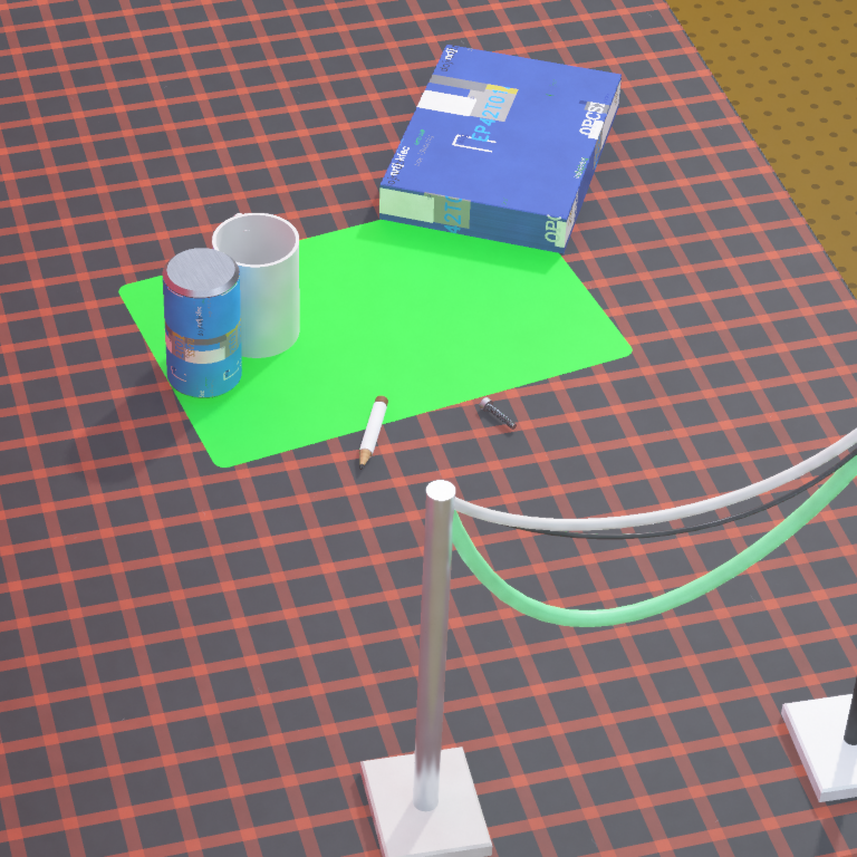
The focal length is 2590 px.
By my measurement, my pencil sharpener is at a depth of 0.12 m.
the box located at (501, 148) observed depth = 2.5 m.
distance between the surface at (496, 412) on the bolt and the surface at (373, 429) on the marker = 0.1 m.
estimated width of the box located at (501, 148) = 0.2 m.
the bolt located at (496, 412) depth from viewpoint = 2.2 m.
